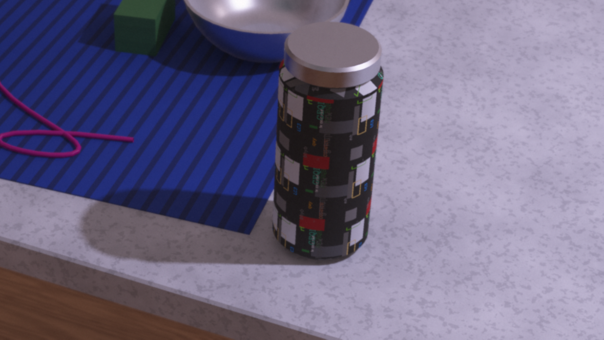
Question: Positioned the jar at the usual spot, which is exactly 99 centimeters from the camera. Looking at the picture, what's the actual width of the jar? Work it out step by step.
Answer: Distance = 99.0 cm (your figure)
Edge pixels: (276, 136), (376, 145)
Size in pixels = √((376 − 276)² + (145 − 136)²) = 100 px
Focal length ≈ 1260 px
Actual size = distance × size in pixels / focal length = 99.0 × 100 / 1260 = 7.9 cm
